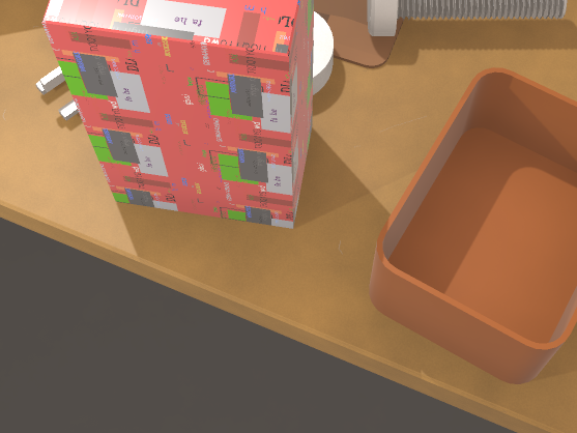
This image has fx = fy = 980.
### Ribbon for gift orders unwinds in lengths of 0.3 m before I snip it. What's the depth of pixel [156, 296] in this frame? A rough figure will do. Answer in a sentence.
Its depth is about 1.47 m.

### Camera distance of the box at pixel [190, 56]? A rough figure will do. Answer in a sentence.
It's roughly 0.38 m from the lens.

